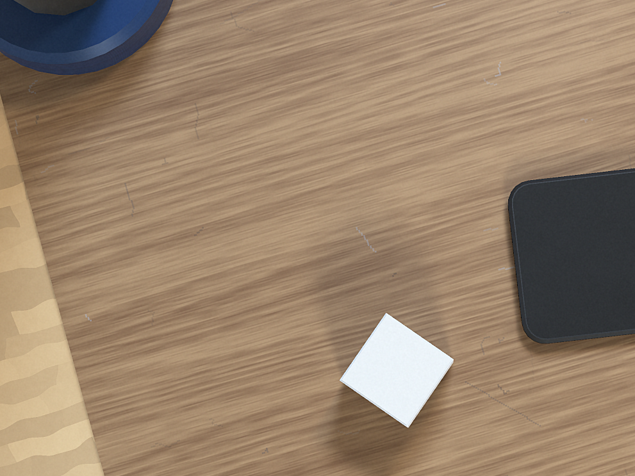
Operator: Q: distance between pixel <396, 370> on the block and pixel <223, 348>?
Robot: About 84 mm.
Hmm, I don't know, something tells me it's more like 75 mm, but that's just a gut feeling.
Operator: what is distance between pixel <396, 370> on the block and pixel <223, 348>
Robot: About 84 mm.
